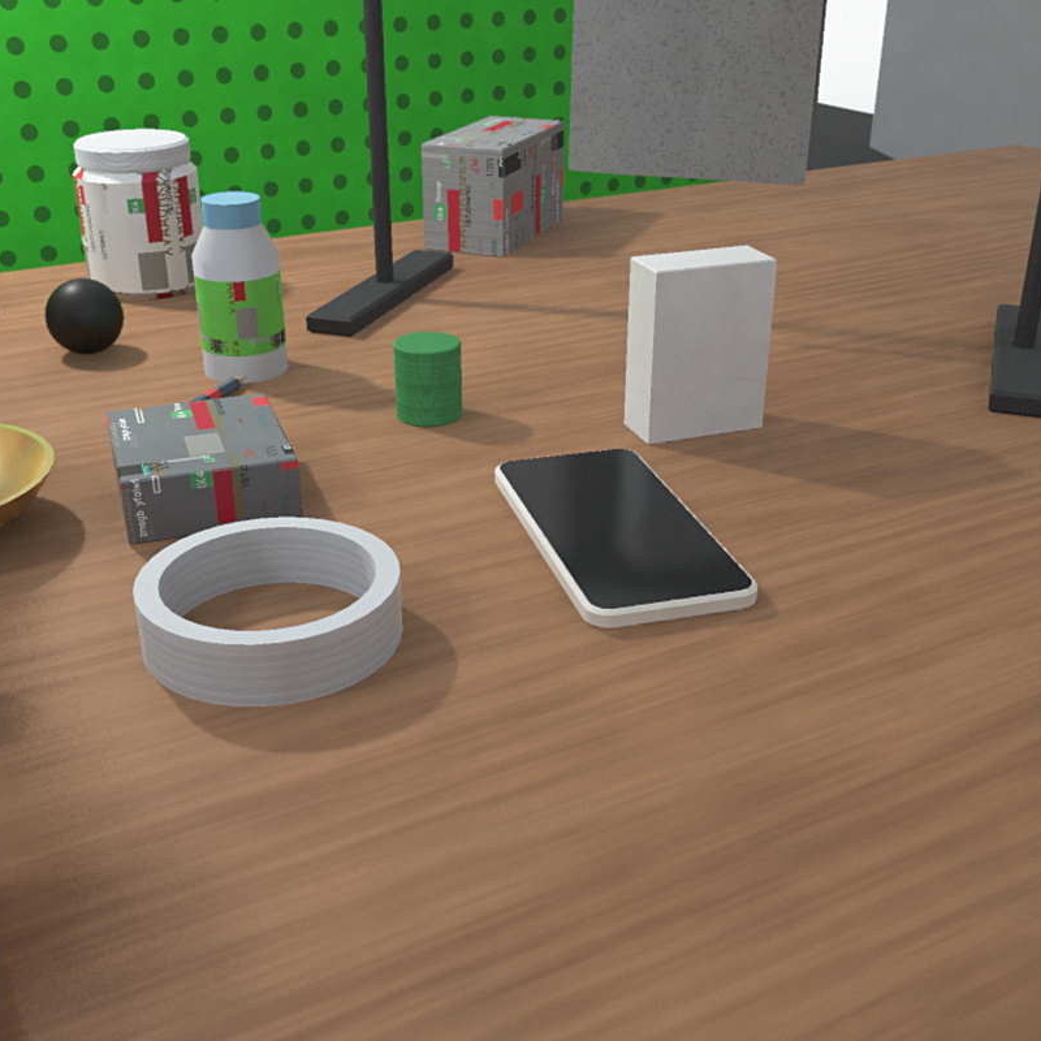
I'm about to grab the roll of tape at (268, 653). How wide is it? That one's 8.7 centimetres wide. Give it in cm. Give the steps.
Actual span = 8.7 cm (from the question)
There's nothing to calculate: the width is 8.7 cm.
